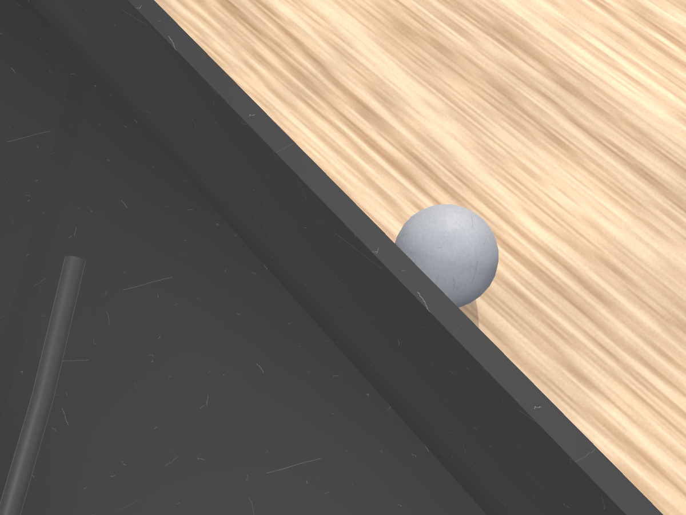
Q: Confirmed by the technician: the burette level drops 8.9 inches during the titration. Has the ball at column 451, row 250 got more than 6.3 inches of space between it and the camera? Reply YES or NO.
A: YES.
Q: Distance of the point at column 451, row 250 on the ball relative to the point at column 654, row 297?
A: 3 inches.
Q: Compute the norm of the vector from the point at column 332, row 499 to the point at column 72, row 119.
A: 7 inches.
